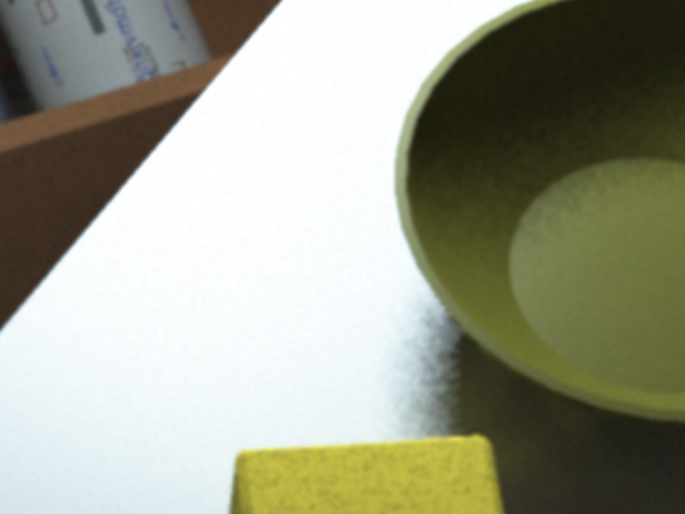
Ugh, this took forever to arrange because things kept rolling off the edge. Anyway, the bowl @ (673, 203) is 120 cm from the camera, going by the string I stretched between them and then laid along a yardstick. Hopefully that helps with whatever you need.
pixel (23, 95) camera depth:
187.9 cm
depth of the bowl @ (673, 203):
120 cm
